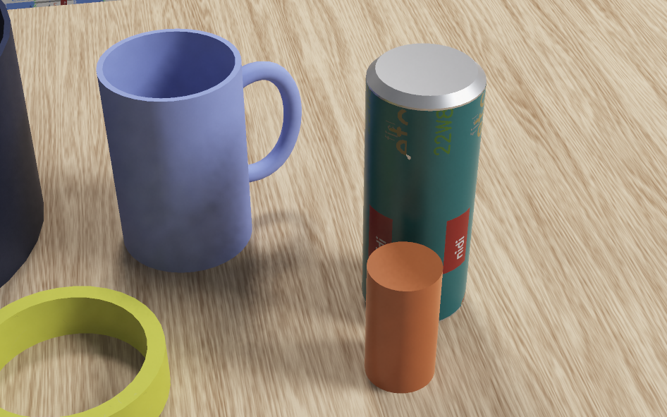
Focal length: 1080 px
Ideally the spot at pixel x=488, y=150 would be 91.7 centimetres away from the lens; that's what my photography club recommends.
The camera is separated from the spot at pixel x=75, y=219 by 60.6 centimetres.
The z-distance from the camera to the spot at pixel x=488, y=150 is 65.8 centimetres.
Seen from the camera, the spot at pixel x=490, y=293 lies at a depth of 55.5 centimetres.
